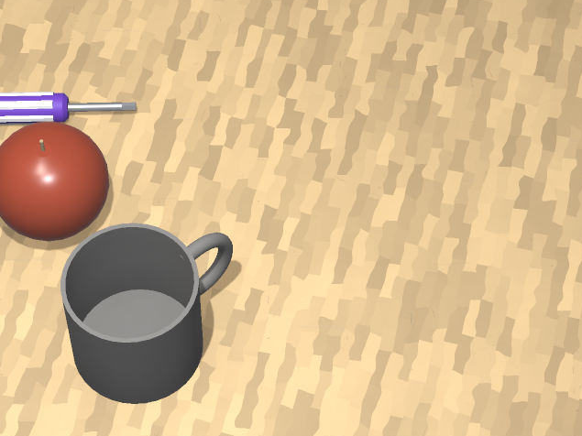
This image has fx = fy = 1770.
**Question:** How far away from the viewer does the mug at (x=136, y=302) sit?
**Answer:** about 1196 millimeters

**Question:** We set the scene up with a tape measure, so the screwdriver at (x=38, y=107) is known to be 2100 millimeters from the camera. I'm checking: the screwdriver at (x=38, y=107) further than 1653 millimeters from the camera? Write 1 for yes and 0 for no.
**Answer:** 1

